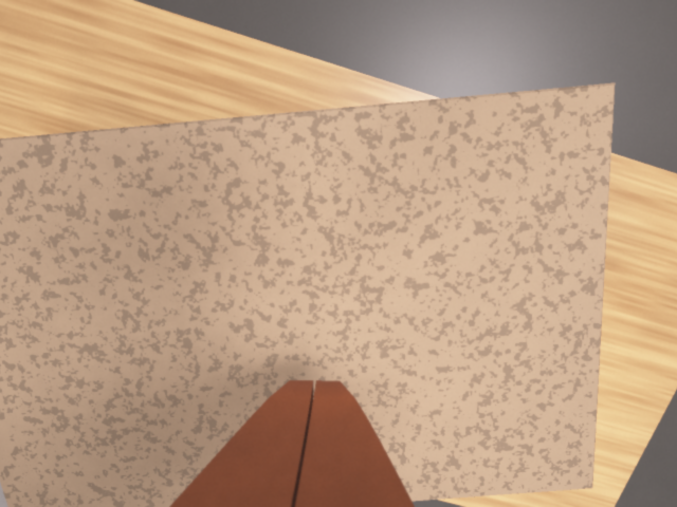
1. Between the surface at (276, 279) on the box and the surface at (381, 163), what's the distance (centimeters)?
Around 5.8 centimetres.
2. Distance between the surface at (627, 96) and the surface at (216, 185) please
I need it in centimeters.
Around 22.6 centimetres.
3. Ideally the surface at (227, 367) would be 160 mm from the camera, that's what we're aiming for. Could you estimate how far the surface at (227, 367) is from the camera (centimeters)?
Around 17.2 centimetres.
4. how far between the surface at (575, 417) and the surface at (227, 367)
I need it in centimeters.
Around 14.3 centimetres.
